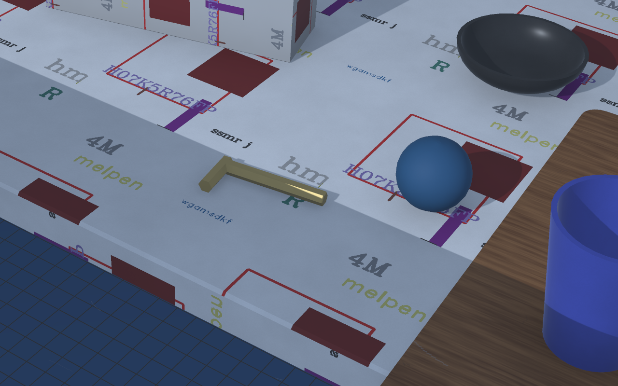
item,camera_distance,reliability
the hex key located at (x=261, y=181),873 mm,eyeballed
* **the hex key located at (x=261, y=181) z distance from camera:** 700 mm
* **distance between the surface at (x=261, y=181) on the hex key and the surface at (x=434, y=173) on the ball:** 108 mm
